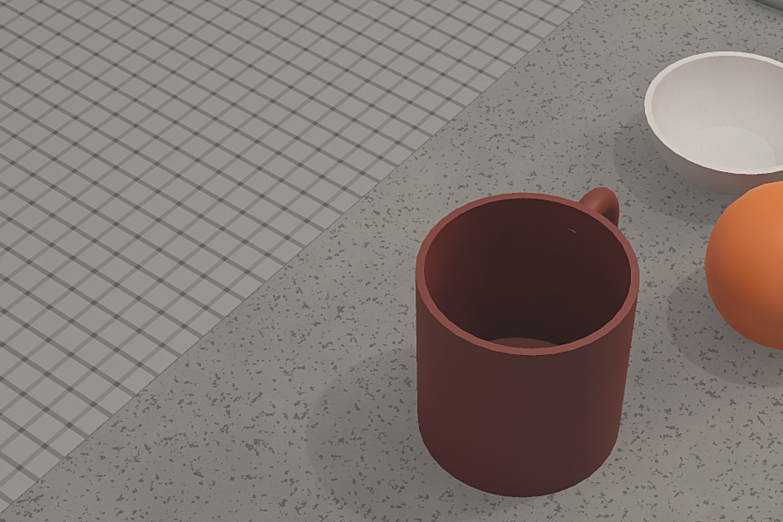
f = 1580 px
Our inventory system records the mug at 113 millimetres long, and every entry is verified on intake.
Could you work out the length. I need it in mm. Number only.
113
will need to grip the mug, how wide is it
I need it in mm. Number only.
76
